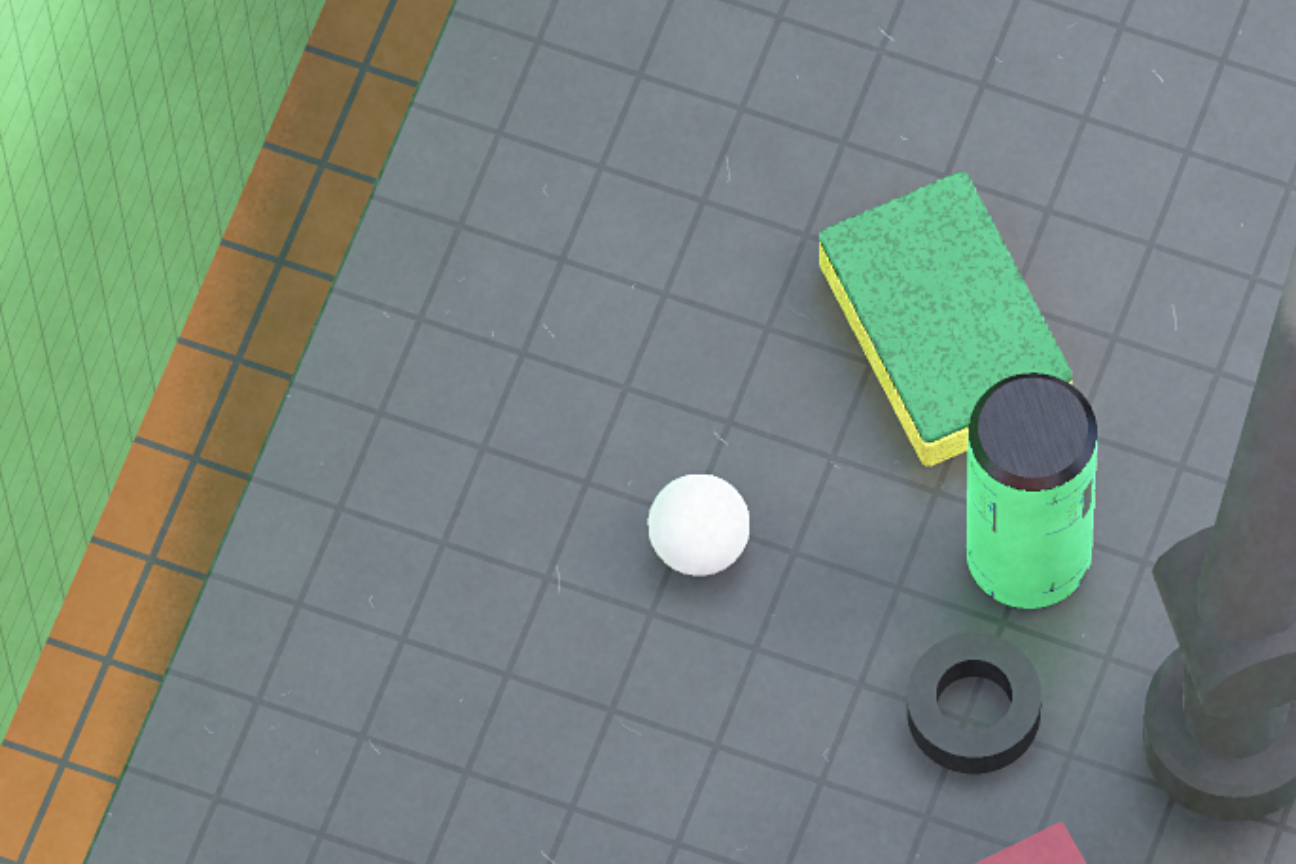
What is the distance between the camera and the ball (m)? roughly 3.83 m
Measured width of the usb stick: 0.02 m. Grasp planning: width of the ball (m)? roughly 0.04 m
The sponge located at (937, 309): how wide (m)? roughly 0.07 m
